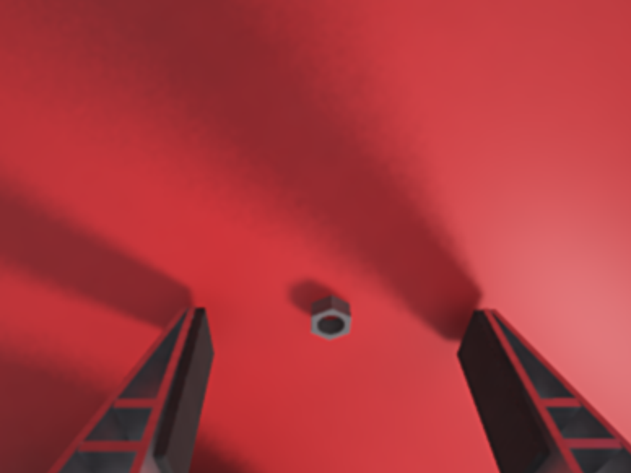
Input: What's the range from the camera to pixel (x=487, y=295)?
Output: That's 9.8cm.
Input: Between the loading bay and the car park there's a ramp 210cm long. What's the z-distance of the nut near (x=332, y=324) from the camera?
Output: Its depth is about 10.1cm.
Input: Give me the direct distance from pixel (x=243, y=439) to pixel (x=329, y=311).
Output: My estimate is 7.4cm.
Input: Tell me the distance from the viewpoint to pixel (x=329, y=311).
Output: It's roughly 9.4cm from the lens.
